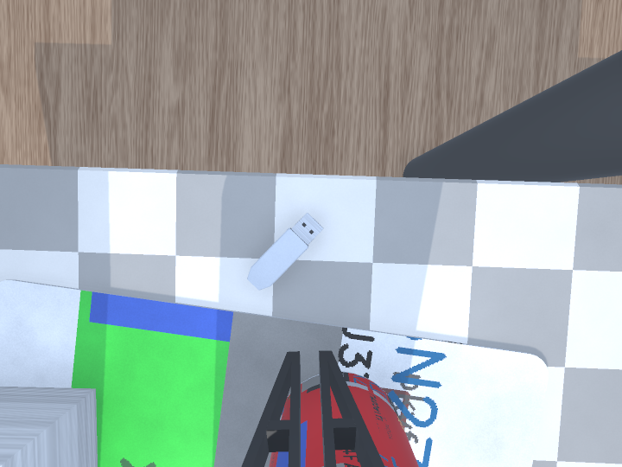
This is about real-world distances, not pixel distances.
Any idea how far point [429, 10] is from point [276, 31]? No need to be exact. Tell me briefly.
approx 13in
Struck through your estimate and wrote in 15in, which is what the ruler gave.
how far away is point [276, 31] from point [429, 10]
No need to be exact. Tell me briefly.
Straight line: 15in.
